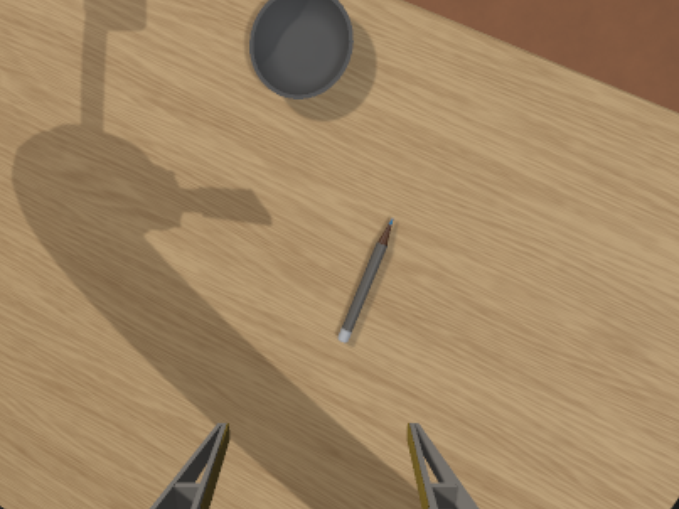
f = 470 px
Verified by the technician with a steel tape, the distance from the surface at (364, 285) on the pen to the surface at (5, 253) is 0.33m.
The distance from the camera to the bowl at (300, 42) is 0.356m.
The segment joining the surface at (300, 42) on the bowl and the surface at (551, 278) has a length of 0.252m.
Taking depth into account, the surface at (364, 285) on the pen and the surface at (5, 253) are 0.33m apart.
